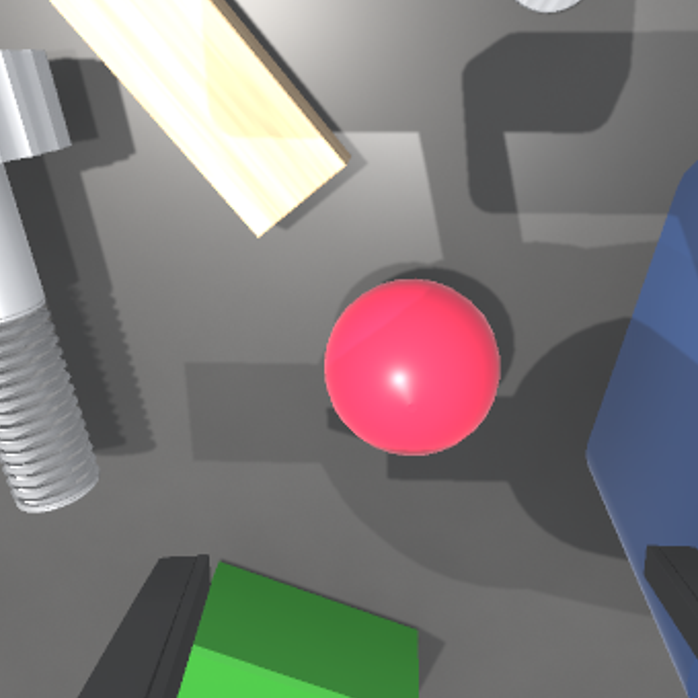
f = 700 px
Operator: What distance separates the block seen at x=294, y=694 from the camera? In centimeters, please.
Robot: About 19 cm
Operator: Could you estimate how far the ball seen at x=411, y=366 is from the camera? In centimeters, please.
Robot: About 14 cm
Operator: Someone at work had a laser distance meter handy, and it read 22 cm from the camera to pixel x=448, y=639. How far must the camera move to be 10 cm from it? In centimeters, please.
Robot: 12 cm
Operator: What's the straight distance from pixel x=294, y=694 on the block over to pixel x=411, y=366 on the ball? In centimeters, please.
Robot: About 10 cm
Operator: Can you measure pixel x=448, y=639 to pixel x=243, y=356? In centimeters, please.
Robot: About 11 cm
